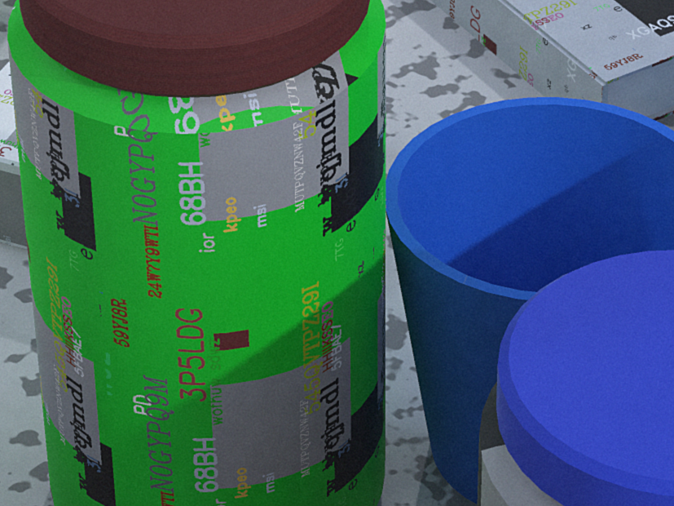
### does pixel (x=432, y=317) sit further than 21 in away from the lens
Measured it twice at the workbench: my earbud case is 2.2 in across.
Yep

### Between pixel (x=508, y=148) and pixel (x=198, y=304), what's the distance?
Around 4.5 in

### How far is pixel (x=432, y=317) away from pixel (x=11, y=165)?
Around 5.8 in

